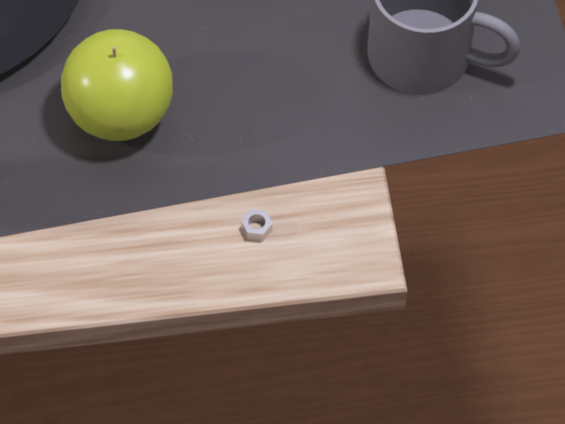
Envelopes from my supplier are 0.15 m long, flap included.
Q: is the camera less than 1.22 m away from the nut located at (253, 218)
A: nope
